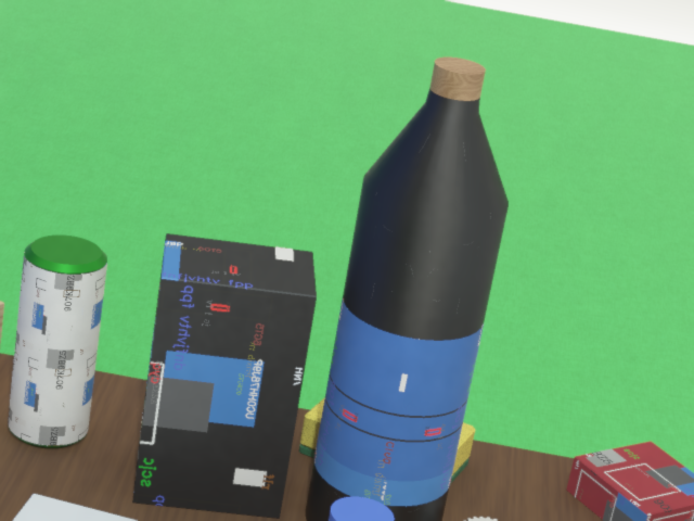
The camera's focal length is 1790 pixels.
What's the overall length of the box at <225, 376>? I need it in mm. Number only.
171
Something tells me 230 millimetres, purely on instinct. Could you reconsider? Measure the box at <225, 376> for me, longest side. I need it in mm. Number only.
171
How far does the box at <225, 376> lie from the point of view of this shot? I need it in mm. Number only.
1100
